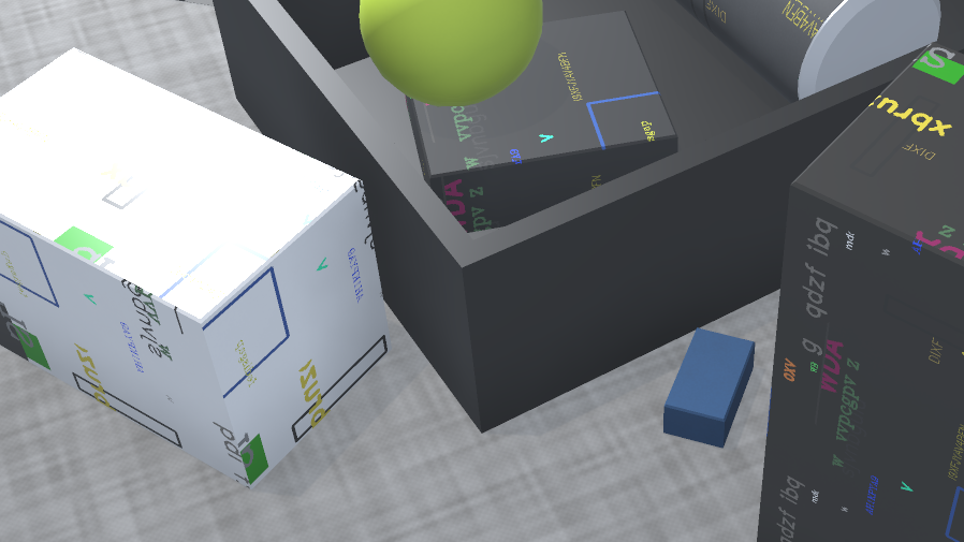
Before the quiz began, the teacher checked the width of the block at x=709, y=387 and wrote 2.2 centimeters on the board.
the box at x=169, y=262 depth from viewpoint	44.2 centimeters
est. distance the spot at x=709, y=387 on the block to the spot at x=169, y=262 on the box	17 centimeters
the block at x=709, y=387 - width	2.2 centimeters
